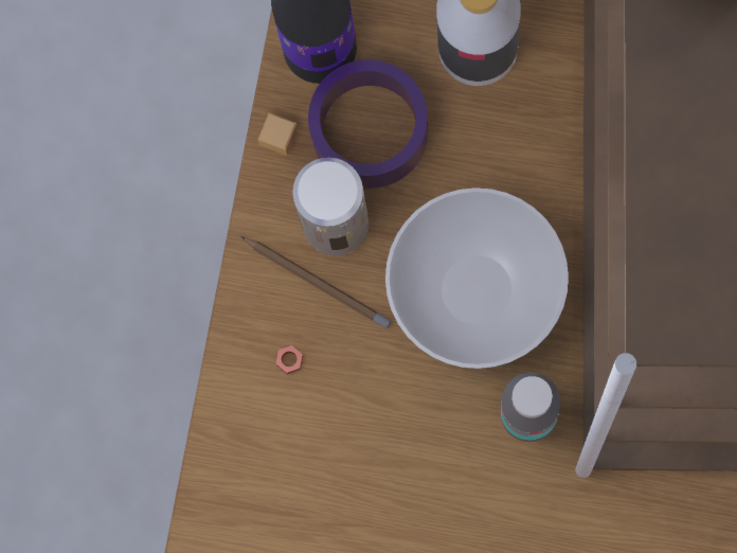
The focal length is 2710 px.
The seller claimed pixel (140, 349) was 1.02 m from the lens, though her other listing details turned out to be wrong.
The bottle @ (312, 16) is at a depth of 2.04 m.
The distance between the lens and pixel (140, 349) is 3.12 m.
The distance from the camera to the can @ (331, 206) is 2.05 m.
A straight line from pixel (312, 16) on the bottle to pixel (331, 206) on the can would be 0.14 m long.
